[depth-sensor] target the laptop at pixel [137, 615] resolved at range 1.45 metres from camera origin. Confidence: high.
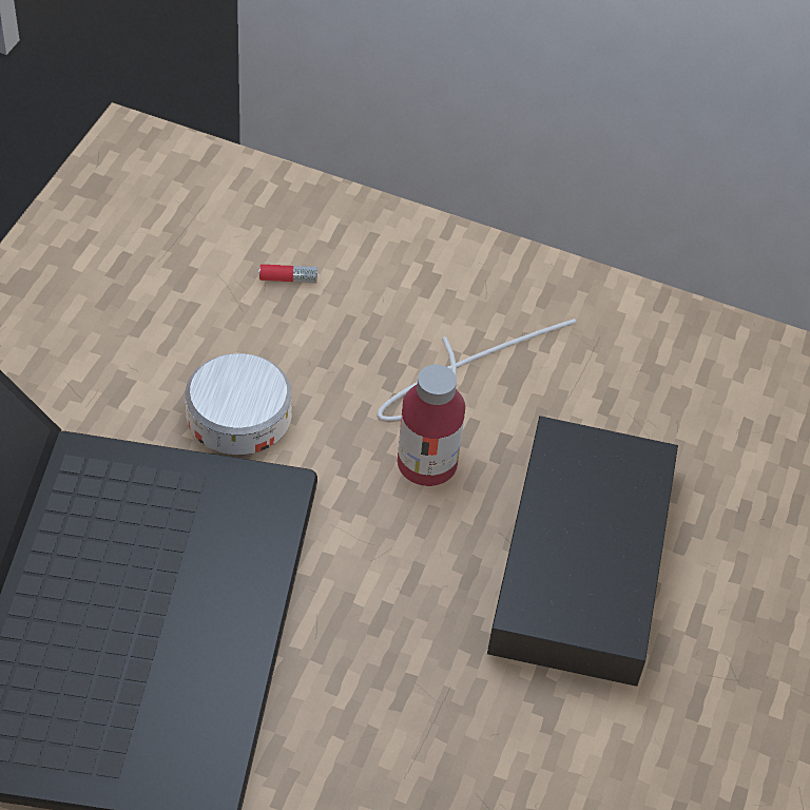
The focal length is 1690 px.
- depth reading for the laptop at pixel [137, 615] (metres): 1.45
